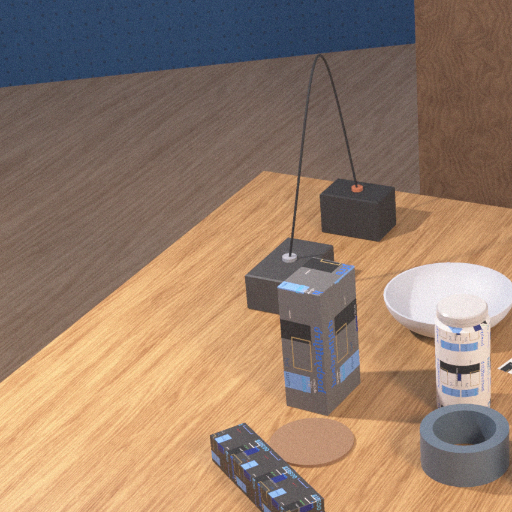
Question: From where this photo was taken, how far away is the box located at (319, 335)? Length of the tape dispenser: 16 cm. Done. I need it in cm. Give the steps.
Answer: Actual size ≈ 19.9 cm
Endpoints: (315, 257), (323, 414)
Apparent size = √((323 - 315)² + (414 - 257)²) = 157 px
Focal length ≈ 1560 px
Depth = focal length × actual size / apparent size = 1560 × 19.9 / 157 = 197.7 cm
